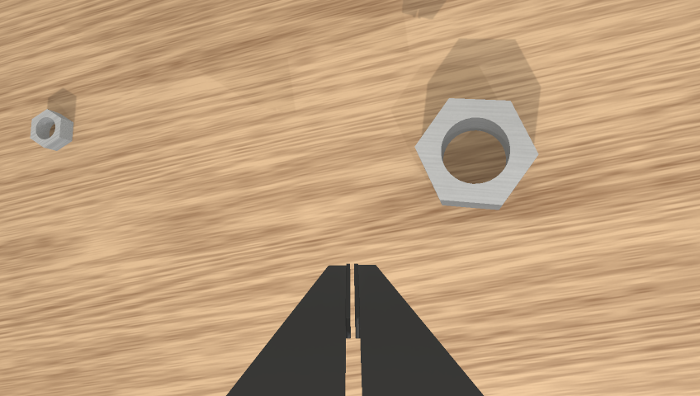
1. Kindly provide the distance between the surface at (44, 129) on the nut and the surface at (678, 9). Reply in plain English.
Around 281 mm, point to point.
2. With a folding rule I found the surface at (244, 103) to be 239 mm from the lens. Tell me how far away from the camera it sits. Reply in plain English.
According to the information above, 239 mm.
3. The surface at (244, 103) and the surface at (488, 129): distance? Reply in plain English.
It comes to 107 mm.
